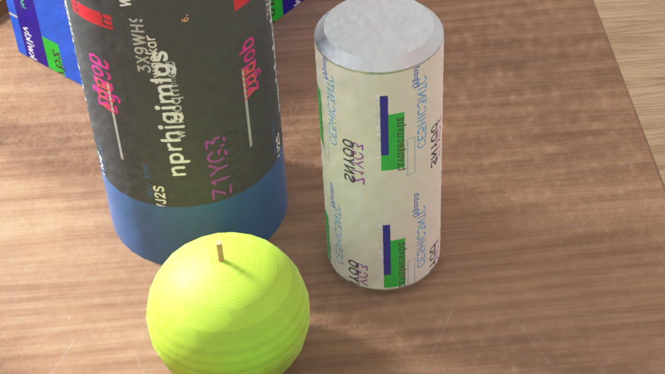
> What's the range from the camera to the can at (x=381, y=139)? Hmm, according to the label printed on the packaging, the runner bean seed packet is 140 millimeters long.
Depth: 542 millimeters.
